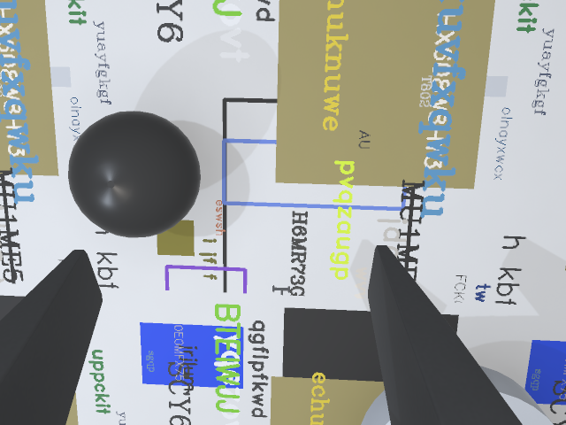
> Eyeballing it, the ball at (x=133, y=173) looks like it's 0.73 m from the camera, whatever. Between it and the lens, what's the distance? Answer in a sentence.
The ball at (x=133, y=173) sits 0.179 m from the camera.
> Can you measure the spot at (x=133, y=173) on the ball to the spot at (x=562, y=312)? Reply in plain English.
Straight-line distance, the spot at (x=133, y=173) on the ball to the spot at (x=562, y=312): 0.224 m.
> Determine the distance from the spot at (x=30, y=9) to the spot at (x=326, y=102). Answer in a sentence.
Measured point to point, the spot at (x=30, y=9) and the spot at (x=326, y=102) are 0.15 m apart.
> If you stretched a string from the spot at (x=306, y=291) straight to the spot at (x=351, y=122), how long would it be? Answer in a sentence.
The direct distance between the spot at (x=306, y=291) and the spot at (x=351, y=122) works out to 0.091 m.
